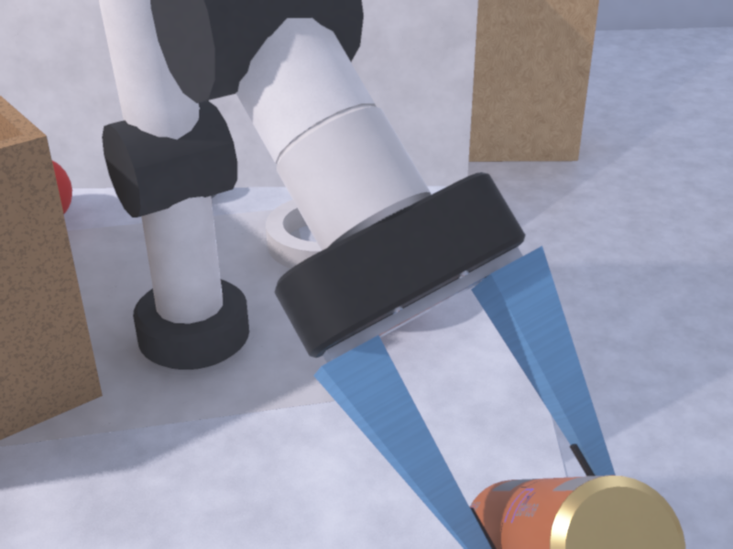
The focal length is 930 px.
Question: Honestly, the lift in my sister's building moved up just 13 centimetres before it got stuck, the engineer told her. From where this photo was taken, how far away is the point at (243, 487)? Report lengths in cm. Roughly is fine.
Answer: ~64 centimetres

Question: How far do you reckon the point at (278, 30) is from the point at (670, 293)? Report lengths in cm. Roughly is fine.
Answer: ~224 centimetres

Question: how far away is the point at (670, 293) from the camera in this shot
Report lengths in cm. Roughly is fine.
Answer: ~247 centimetres

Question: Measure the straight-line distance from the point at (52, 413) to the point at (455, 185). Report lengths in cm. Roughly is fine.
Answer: ~42 centimetres

